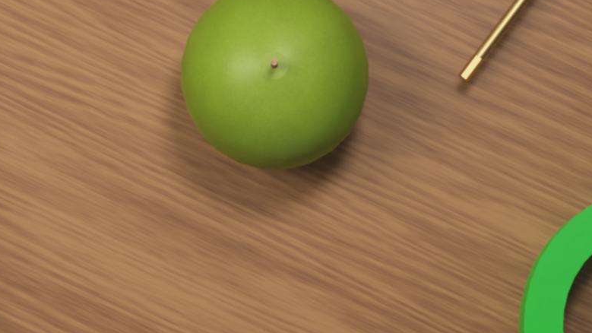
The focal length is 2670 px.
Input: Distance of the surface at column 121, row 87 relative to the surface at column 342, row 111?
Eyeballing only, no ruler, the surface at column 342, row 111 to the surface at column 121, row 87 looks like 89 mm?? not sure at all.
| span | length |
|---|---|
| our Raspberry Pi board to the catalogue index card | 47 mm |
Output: Straight-line distance, the surface at column 342, row 111 to the surface at column 121, row 87: 99 mm.
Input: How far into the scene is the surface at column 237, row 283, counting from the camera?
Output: Seen from the camera, the surface at column 237, row 283 lies at a depth of 1018 mm.
